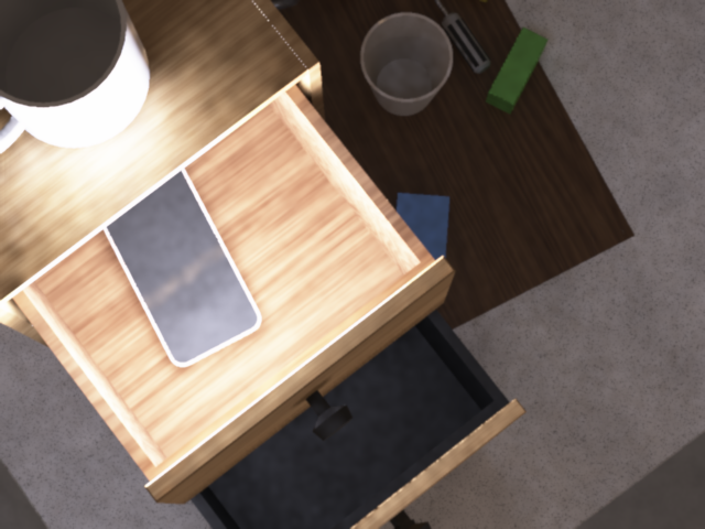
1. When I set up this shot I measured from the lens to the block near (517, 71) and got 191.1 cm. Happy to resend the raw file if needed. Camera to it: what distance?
191.1 cm
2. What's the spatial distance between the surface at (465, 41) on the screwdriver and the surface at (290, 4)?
21.8 cm
